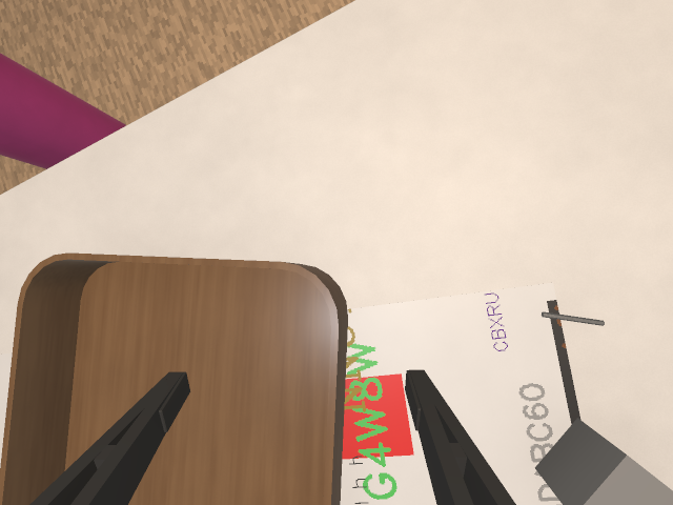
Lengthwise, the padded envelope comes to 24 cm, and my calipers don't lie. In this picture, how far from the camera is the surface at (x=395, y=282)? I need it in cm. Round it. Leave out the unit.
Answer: 20
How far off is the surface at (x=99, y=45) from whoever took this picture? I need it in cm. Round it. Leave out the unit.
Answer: 116
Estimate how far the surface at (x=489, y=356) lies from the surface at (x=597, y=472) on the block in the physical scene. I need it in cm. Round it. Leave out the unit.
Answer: 7
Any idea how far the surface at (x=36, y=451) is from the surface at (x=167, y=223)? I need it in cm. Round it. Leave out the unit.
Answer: 17
